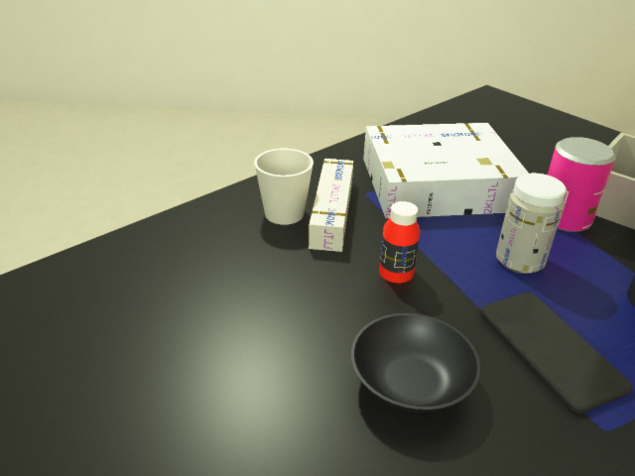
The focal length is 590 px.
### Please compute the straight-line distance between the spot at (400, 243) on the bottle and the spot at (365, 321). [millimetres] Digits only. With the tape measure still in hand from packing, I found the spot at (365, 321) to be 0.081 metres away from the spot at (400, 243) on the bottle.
81

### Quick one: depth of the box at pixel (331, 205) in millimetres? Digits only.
639

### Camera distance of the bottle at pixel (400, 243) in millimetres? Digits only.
558

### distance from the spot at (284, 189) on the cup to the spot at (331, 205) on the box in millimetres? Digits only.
54

